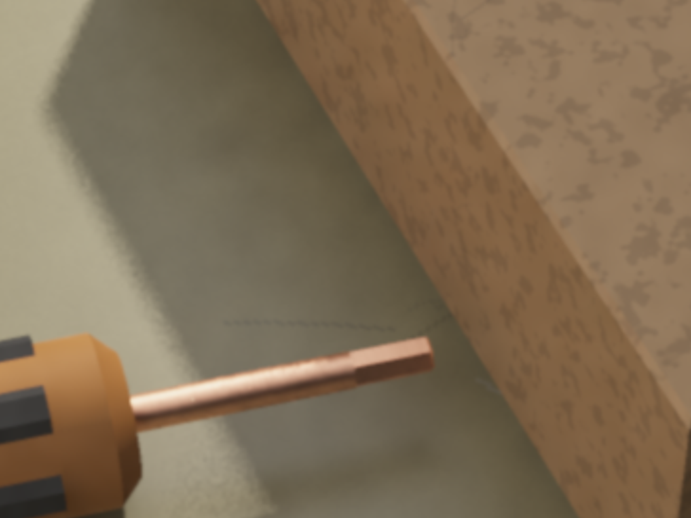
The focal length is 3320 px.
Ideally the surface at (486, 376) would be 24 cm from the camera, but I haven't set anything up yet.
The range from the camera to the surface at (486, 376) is 42.3 cm.
